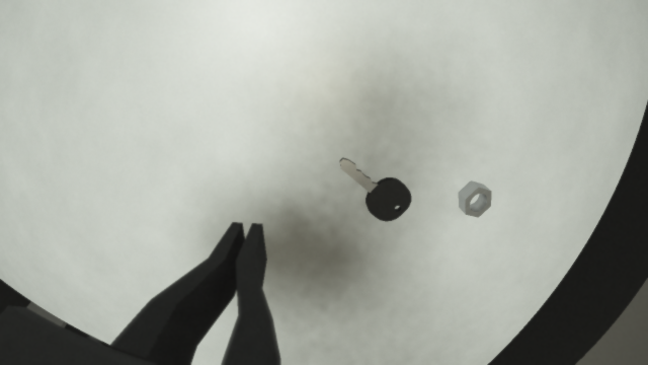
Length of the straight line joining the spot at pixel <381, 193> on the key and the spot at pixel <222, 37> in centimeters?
Around 12 centimetres
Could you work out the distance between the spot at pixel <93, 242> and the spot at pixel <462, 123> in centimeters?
Around 27.3 centimetres
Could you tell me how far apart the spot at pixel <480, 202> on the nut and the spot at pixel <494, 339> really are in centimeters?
Around 19.7 centimetres
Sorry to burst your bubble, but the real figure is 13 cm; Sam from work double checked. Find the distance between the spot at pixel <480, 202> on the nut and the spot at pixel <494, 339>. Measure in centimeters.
13 centimetres
